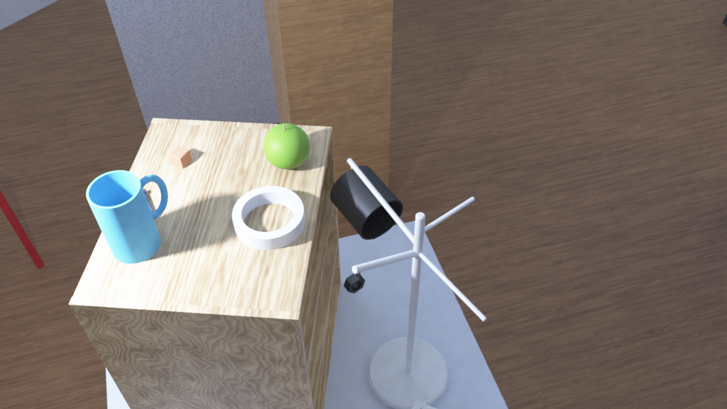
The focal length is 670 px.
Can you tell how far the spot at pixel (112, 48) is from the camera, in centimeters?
344.1 cm.
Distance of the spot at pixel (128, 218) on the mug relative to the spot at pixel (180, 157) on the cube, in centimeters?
19.5 cm.
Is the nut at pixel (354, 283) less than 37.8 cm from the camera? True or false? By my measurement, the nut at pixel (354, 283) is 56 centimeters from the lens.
False.
